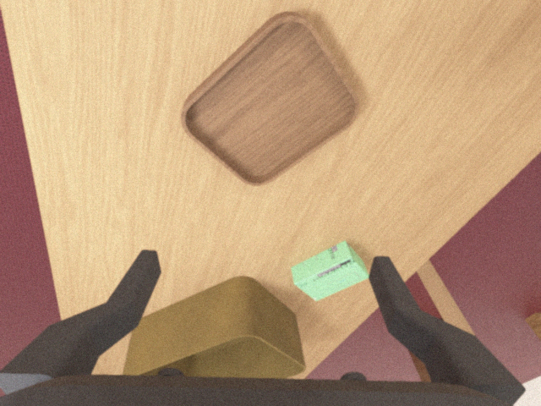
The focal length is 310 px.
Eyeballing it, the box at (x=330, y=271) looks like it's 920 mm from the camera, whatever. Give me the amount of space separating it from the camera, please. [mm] 424 mm
